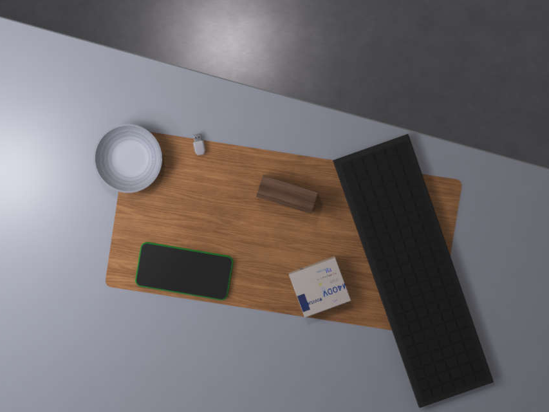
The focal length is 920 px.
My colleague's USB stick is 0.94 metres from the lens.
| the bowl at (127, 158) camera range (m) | 1.51 |
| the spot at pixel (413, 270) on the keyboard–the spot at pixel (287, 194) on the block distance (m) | 0.24 |
